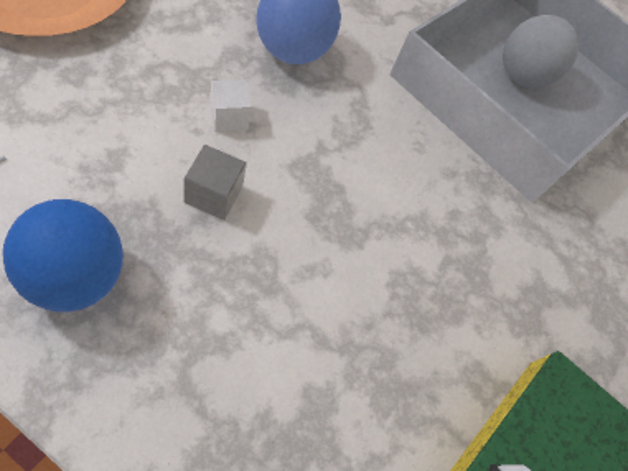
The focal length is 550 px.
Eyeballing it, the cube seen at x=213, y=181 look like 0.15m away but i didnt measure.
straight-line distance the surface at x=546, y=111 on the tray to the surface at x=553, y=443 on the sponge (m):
0.291
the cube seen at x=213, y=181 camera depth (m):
0.359
